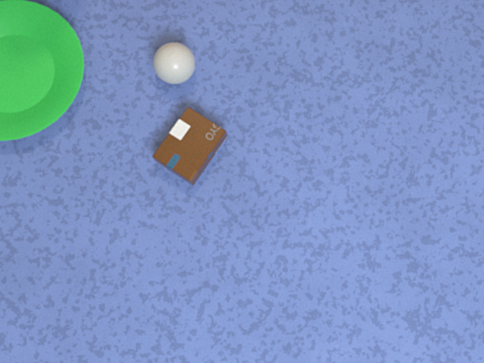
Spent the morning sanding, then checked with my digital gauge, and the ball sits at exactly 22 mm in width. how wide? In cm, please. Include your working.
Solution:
Actual span = 2.2 cm (given)
Answer: 2.2 cm
